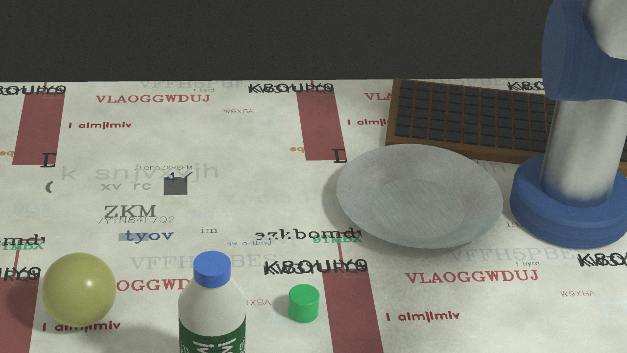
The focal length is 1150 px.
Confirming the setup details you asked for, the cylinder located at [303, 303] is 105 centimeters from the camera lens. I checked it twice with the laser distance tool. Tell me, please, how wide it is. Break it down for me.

Depth ≈ 105.0 cm (from the question)
Opposite edges: (288, 302), (318, 304)
Apparent size = √((318 − 288)² + (304 − 302)²) = 30 px
True size = depth × apparent size / focal length = 105.0 × 30 / 1150 = 2.7 cm
